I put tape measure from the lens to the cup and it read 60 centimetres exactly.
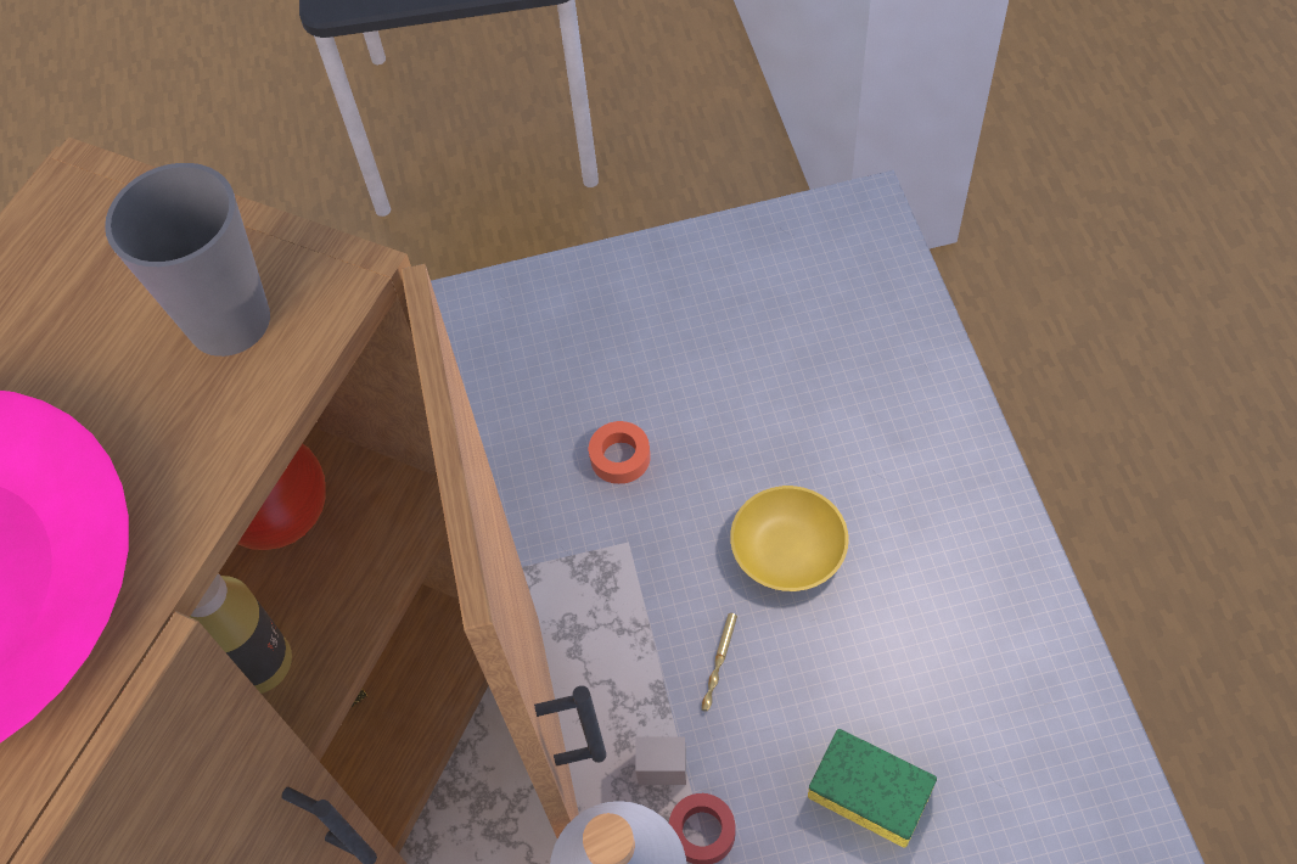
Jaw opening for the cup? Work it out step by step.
Distance from the camera ≈ 60.0 cm (your figure)
Edges: (153, 295), (241, 220)
Size in pixels = √((241 − 153)² + (295 − 220)²) = 116 px
Focal length ≈ 1400 px
Actual size = distance from the camera × size in pixels ÷ focal length = 60.0 × 116 ÷ 1400 = 5.0 cm
